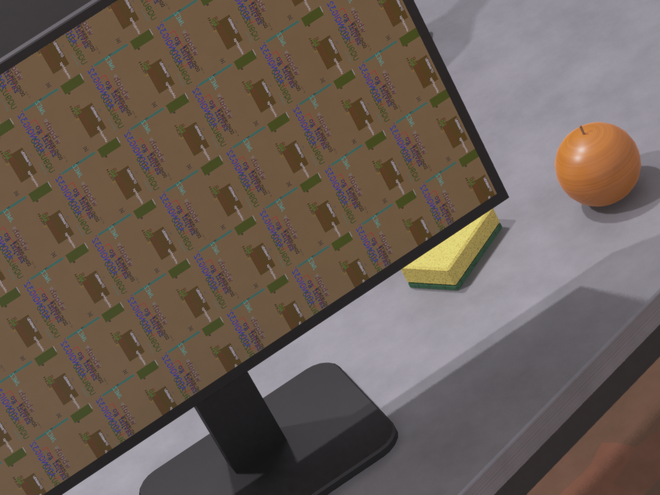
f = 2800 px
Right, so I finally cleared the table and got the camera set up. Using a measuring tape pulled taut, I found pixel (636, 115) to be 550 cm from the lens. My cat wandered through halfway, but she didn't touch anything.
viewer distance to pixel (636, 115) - 550 cm.
